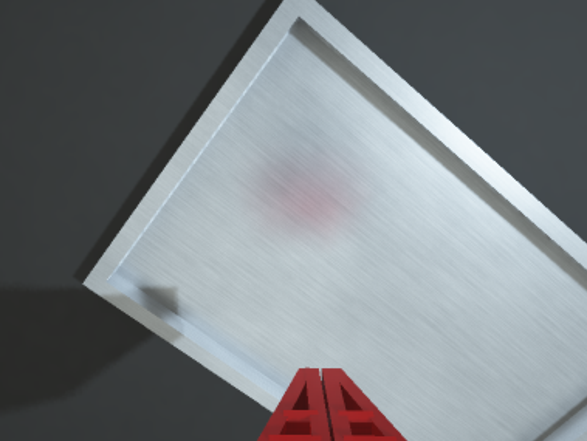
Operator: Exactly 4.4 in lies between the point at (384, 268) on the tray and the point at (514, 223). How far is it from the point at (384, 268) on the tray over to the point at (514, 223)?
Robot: 4.4 in
